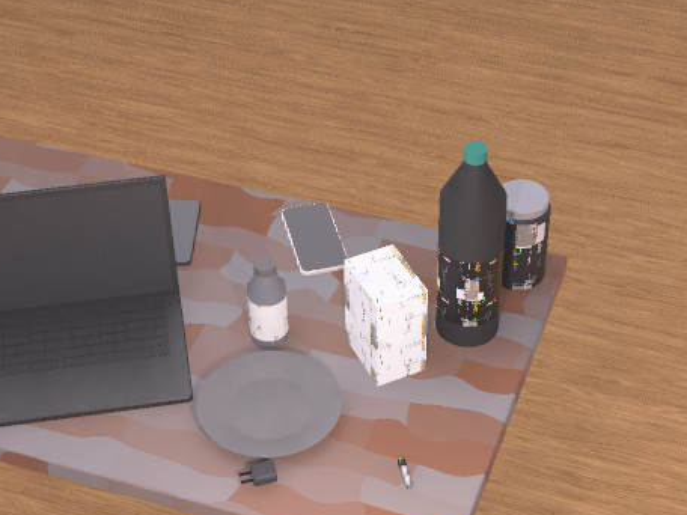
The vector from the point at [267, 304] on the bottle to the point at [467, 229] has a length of 0.29m.
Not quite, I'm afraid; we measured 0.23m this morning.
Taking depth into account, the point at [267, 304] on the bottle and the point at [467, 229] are 0.23m apart.
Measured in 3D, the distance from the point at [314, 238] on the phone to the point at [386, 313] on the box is 0.26m.
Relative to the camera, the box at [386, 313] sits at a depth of 1.58m.
